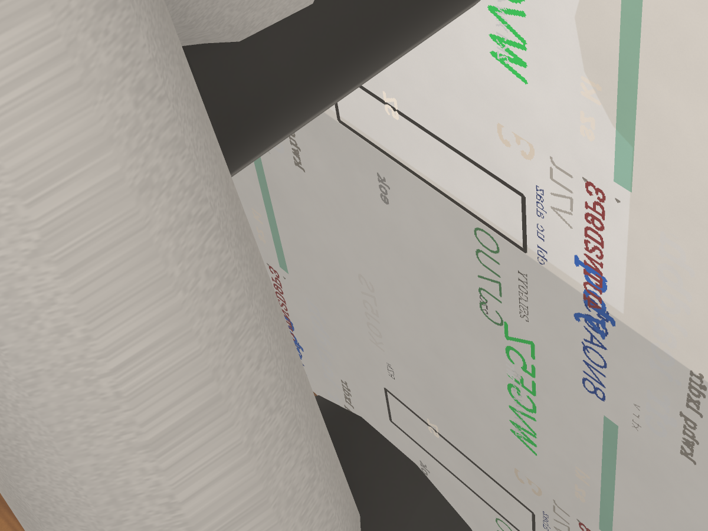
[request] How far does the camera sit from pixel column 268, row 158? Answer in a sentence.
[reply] Pixel column 268, row 158 sits about 98.3 cm away.
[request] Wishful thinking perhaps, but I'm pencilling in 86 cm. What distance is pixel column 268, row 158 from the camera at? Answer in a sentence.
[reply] Its depth is about 98.3 cm.
